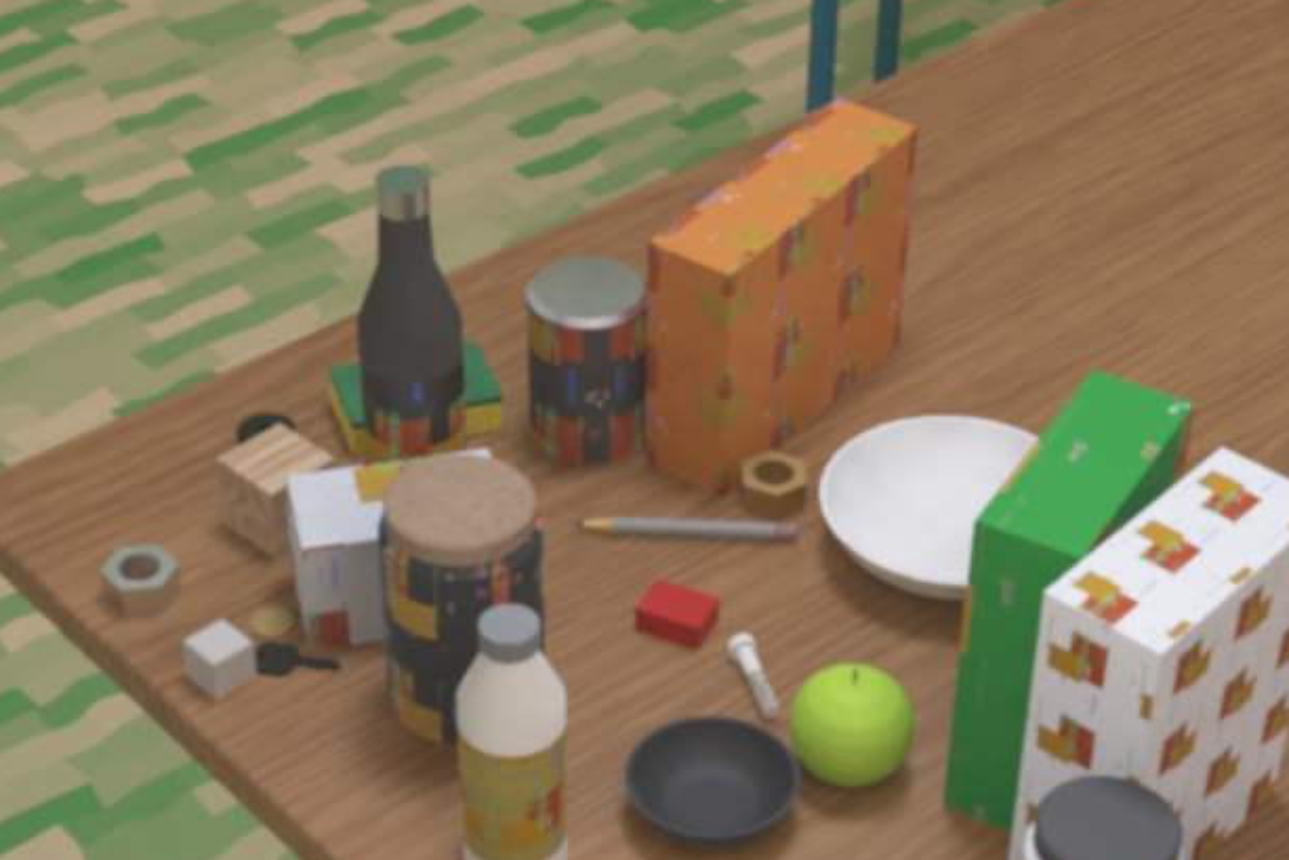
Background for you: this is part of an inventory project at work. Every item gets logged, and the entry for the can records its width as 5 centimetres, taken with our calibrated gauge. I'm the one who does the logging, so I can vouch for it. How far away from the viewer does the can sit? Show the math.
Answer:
True span = 5.0 cm (as stated)
Opposite edges: (528, 361), (644, 361)
Span in the image = 644 - 528 = 116 px
Focal length ≈ 2850 px
Depth = focal length × true span / span in the image = 2850 × 5.0 / 116 = 122.8 cm
